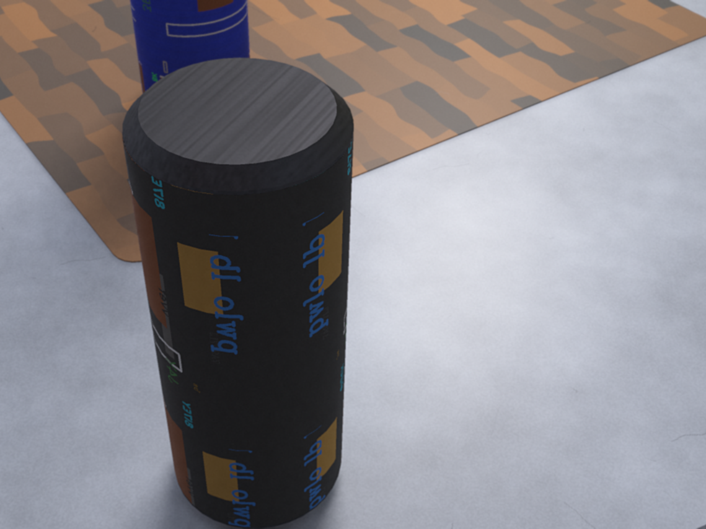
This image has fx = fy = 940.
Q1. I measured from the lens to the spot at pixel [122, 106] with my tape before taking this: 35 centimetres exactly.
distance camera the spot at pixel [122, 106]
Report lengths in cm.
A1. 35

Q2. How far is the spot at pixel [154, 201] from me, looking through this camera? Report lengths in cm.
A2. 15.9

